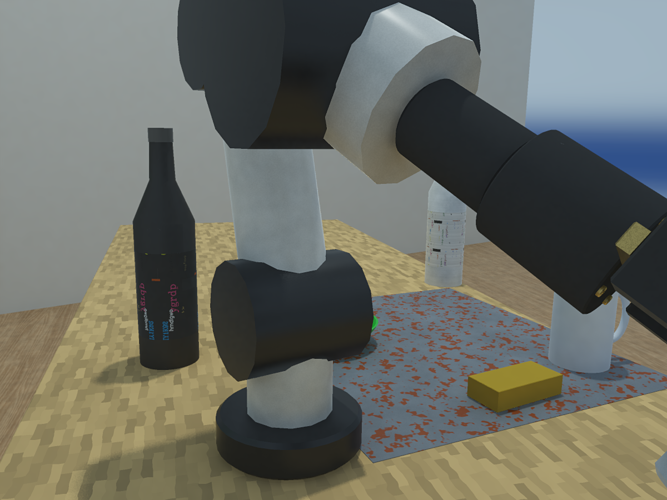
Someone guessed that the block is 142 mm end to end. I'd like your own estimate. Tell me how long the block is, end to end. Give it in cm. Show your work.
Depth ~ 66.7 cm
Edges: (470, 397), (562, 374)
Size in the image = sqrt((562 - 470)**2 + (397 - 374)**2) = 95 px
Focal length ~ 580 px
Physical size = depth * size in the image / focal length = 66.7 * 95 / 580 = 10.9 cm
